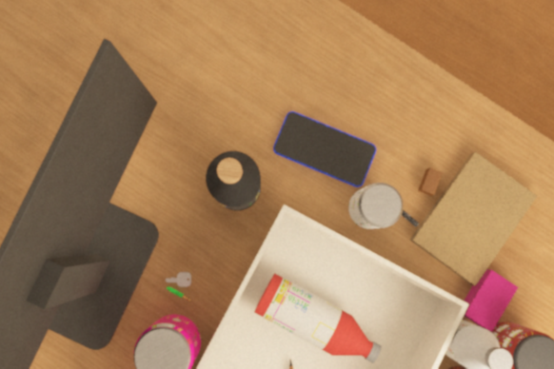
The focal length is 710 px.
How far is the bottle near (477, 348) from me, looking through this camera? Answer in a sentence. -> I'd estimate 37.6in.
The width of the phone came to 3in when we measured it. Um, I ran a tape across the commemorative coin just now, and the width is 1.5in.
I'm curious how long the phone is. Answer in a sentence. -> It's 6.3in long.
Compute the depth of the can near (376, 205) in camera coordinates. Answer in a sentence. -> The camera is 41.4in from the can near (376, 205).
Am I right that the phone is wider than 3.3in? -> nope
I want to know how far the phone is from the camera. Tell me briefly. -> Depth: 46.5in.
